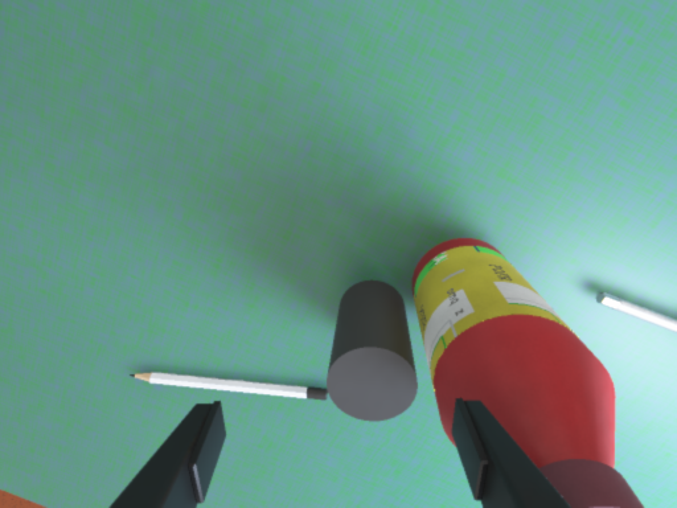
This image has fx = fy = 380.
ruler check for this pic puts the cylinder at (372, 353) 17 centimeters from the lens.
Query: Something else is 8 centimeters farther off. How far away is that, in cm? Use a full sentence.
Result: That comes to 25 centimeters.
